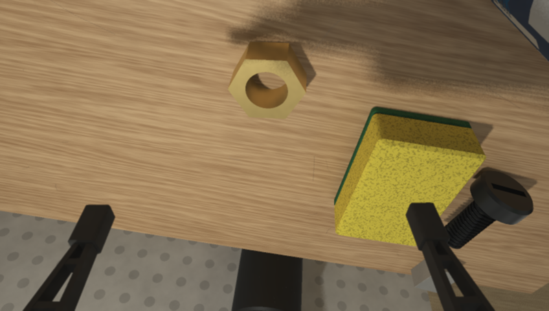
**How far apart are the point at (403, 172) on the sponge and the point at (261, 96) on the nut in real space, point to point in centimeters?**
9.8

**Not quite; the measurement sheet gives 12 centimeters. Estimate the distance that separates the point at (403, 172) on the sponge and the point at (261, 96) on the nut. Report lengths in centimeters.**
12

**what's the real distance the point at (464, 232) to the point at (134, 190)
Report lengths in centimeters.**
32.8

